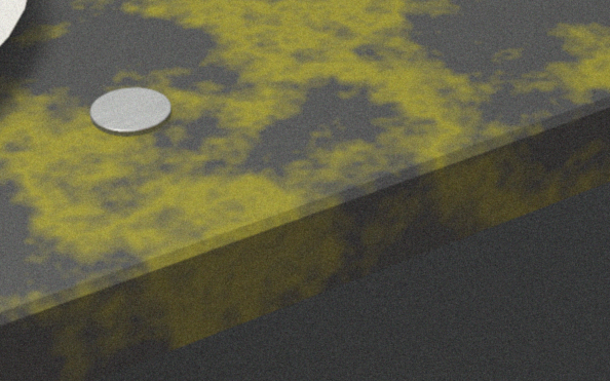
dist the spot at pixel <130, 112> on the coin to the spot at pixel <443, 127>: 0.083 m
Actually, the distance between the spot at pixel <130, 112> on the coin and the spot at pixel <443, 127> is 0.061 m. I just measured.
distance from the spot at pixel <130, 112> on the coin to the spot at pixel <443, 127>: 0.061 m
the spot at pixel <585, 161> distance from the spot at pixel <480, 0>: 0.05 m
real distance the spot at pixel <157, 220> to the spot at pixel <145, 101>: 0.038 m
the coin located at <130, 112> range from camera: 0.271 m
